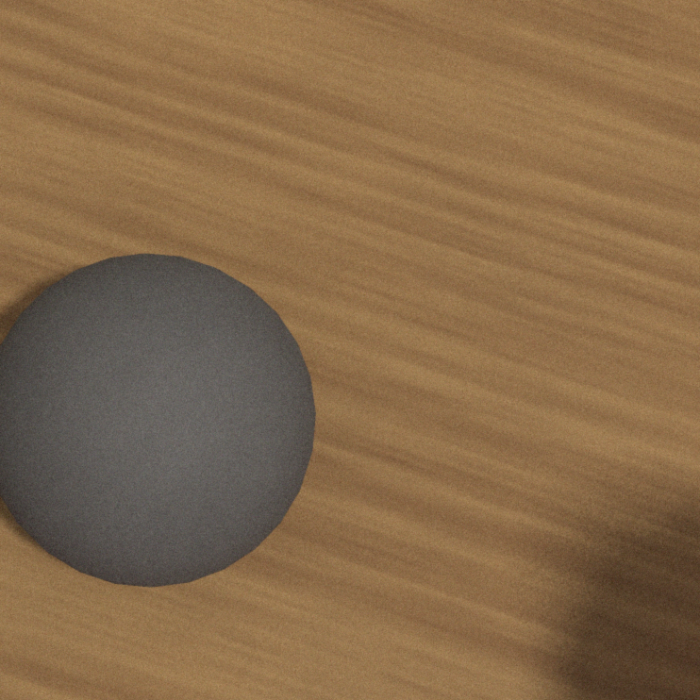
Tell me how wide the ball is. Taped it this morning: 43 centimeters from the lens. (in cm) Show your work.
Distance ≈ 43.0 cm (your figure)
Opposite edges: (7, 335), (290, 505)
Size in the image = √((290 − 7)² + (505 − 335)²) = 330 px
Focal length ≈ 1700 px
Actual size = distance × size in the image ÷ focal length = 43.0 × 330 ÷ 1700 = 8.3 cm
